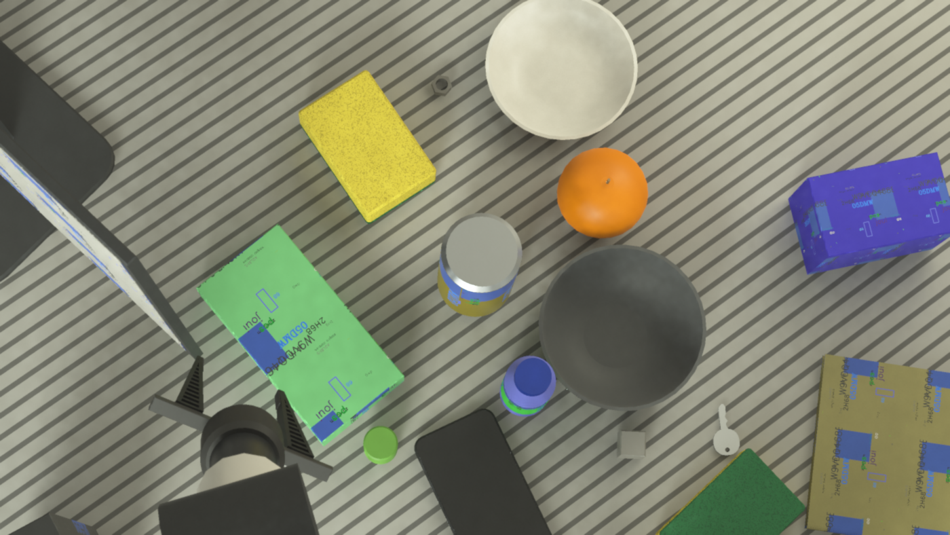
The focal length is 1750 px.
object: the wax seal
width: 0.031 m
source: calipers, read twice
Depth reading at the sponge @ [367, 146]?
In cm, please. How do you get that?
True size ≈ 7.5 cm
Edges: (331, 170), (402, 122)
Apparent size = √((402 − 331)² + (170 − 122)²) = 86 px
Distance from the camera = focal length × true size ÷ apparent size = 1750 × 7.5 ÷ 86 = 152.6 cm
